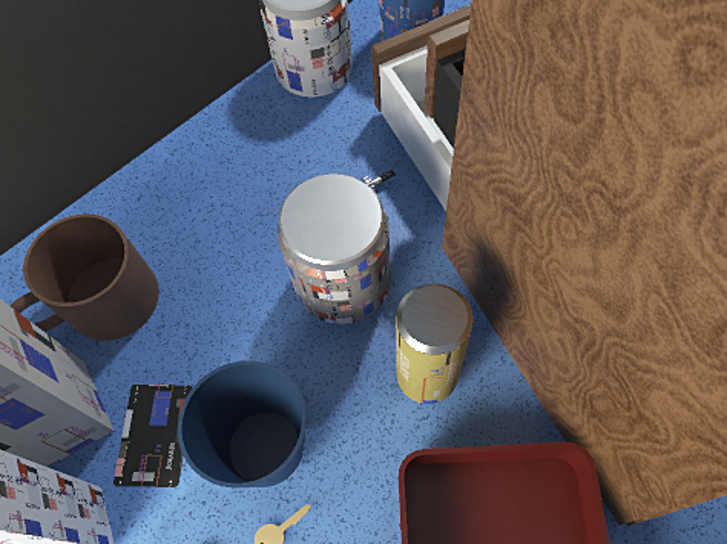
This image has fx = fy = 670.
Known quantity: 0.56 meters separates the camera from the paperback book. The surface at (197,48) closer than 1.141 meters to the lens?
Yep

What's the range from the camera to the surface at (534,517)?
0.516 meters

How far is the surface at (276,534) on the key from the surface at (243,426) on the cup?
0.092 meters

